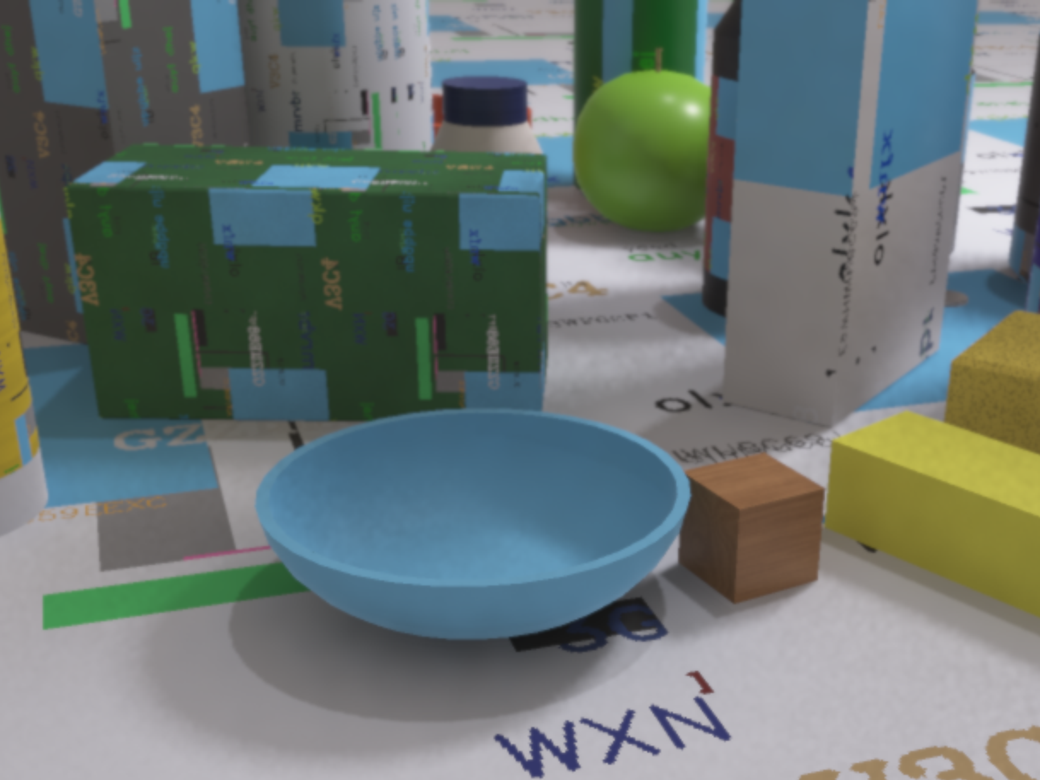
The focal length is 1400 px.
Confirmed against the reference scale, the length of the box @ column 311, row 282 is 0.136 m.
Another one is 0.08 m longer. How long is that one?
0.216 m.
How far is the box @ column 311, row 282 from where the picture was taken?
0.412 m.
